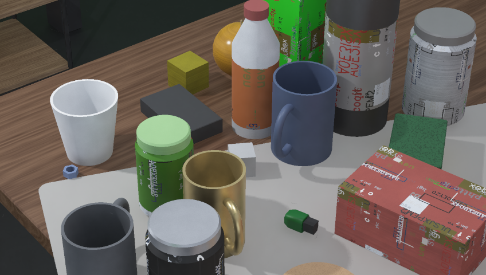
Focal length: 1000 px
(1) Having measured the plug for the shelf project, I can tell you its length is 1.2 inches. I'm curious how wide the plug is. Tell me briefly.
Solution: 0.6 inches wide.
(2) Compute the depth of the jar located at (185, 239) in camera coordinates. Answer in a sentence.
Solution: The depth is 29.6 inches.
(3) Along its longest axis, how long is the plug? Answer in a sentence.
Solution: You said it's 1.2 inches.
